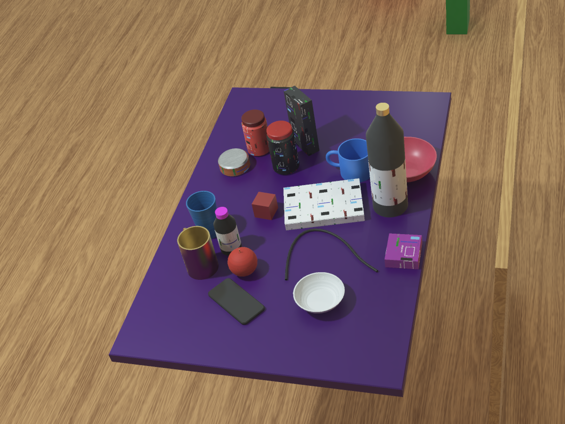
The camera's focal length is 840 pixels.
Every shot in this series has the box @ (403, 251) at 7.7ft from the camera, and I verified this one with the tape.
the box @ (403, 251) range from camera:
7.7ft
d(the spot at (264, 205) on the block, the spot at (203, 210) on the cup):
0.7ft
